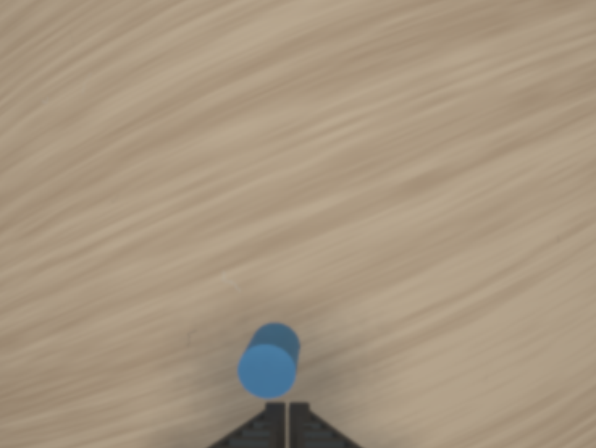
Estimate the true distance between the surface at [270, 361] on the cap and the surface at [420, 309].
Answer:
roughly 6.1 cm
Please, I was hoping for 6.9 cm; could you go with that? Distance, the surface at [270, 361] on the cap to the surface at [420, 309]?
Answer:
roughly 6.1 cm
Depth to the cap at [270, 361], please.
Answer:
roughly 13.4 cm
